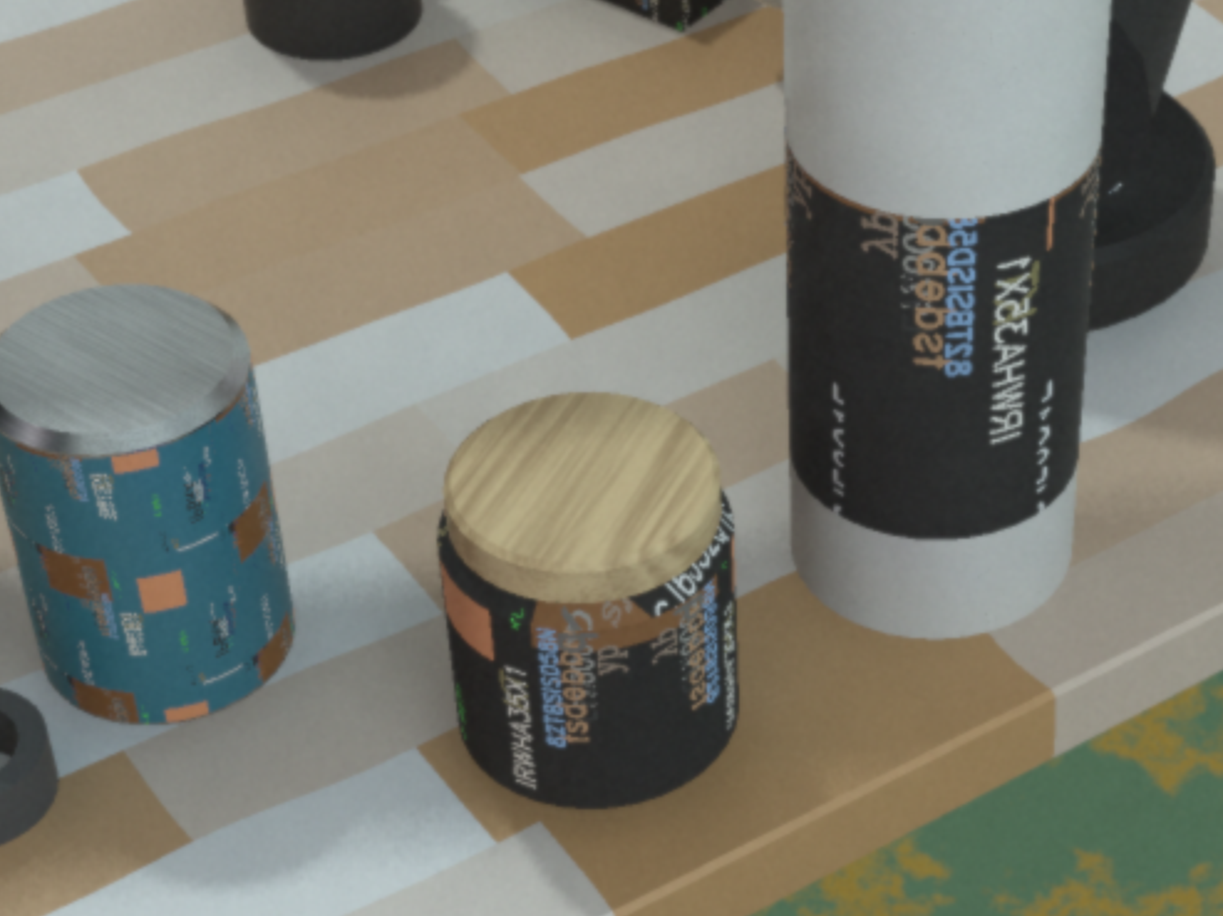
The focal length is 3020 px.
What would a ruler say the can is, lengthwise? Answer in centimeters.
~12.6 cm

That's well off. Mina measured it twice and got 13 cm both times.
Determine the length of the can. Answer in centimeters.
13 cm

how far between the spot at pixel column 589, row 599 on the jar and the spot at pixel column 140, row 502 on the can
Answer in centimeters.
~13.1 cm

